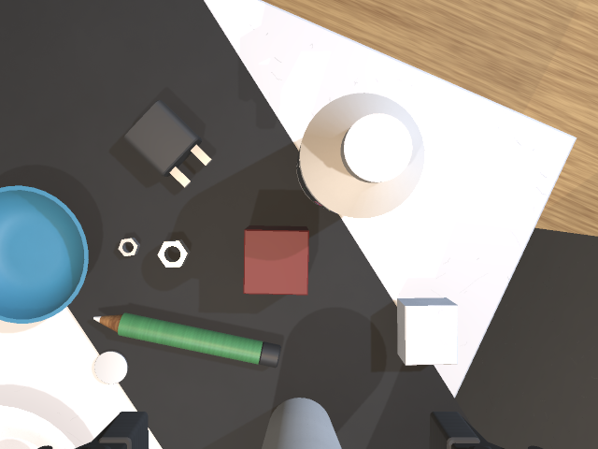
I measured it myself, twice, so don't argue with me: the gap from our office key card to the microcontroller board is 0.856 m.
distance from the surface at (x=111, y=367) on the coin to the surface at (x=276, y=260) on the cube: 0.161 m
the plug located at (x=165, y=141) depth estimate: 0.328 m
